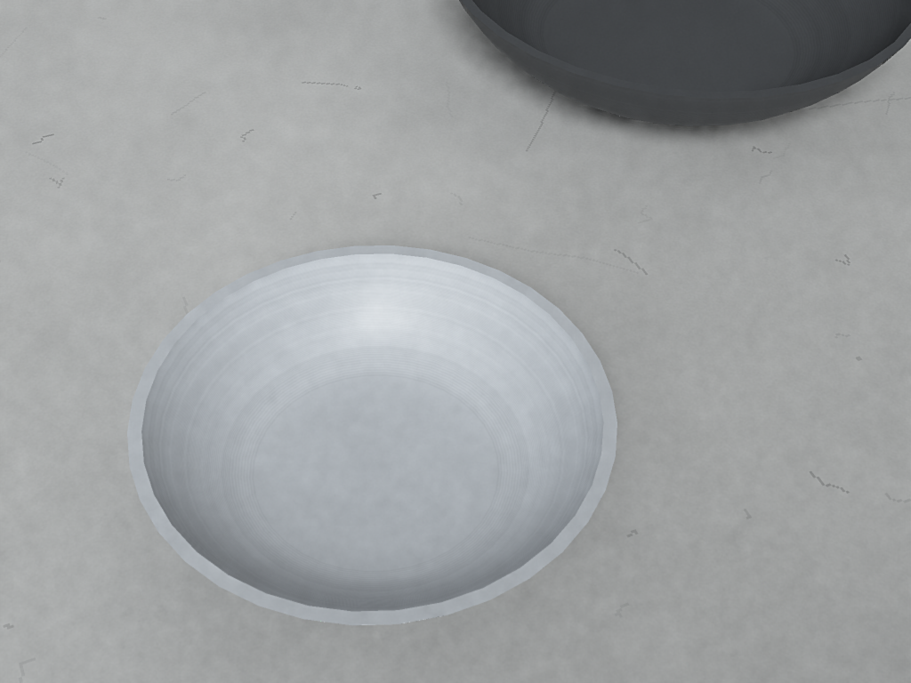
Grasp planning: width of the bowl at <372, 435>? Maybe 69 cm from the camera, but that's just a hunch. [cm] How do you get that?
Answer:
Distance ≈ 27.8 cm
Endpoints: (127, 435), (616, 435)
Apparent span = 616 - 127 = 489 px
Focal length ≈ 1300 px
Real span = distance × apparent span / focal length = 27.8 × 489 / 1300 = 10.5 cm
